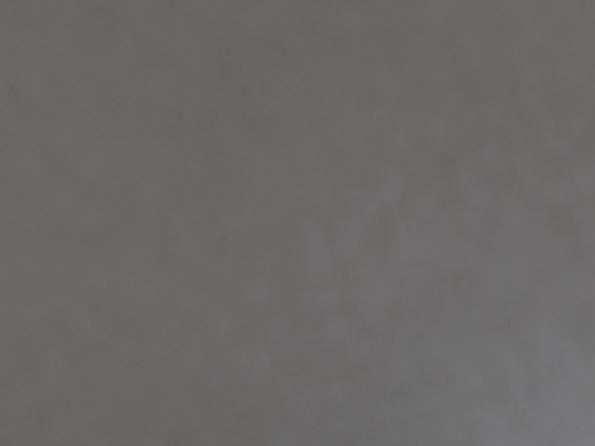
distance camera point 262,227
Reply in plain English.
Measured from the camera, point 262,227 is 73.1 centimeters away.
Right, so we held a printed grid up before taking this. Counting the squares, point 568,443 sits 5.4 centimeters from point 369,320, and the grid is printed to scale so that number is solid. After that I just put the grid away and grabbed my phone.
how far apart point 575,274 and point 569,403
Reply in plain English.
Measured point to point, point 575,274 and point 569,403 are 3.2 centimeters apart.
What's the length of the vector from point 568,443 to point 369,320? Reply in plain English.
Taking depth into account, point 568,443 and point 369,320 are 5.4 centimeters apart.
